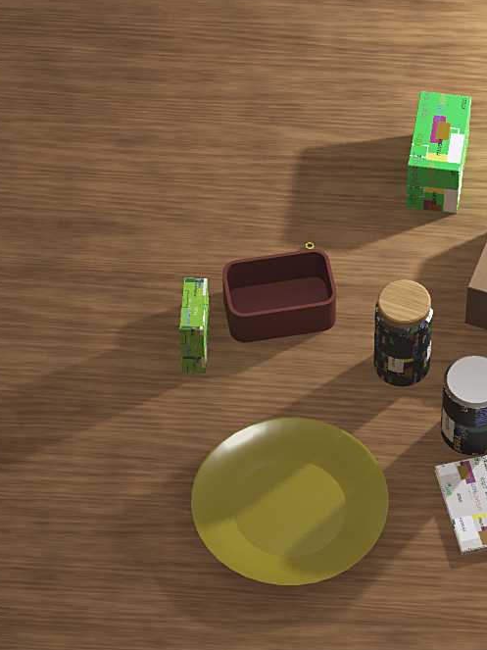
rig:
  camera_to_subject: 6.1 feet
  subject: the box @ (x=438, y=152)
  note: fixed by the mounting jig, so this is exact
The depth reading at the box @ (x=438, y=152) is 6.1 feet.
